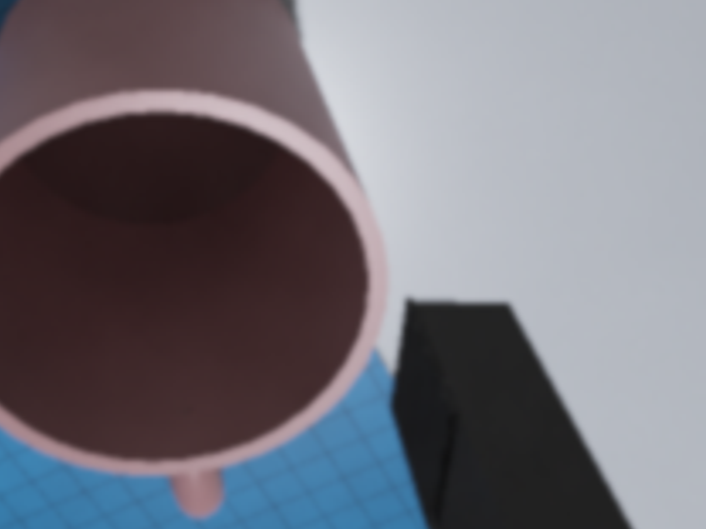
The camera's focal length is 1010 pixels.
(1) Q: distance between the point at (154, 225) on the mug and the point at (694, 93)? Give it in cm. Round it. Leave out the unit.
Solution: 13
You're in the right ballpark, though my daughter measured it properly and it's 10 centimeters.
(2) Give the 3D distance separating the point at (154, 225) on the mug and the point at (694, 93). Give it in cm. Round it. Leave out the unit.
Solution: 10
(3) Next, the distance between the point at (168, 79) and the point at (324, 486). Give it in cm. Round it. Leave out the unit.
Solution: 14
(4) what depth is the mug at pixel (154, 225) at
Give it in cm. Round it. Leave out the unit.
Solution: 18
